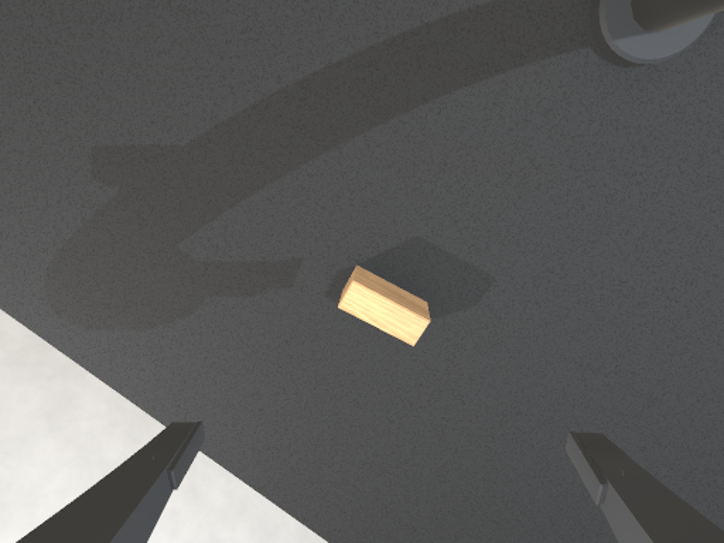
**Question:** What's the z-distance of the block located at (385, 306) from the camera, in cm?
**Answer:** approximately 38.4 centimeters

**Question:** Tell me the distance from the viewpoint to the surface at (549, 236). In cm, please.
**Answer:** approximately 39.8 centimeters

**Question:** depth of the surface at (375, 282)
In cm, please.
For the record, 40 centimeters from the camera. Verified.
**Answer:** 40 centimeters

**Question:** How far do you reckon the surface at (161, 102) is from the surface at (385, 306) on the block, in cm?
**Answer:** approximately 28 centimeters

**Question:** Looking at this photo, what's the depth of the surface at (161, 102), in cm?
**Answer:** approximately 37.8 centimeters

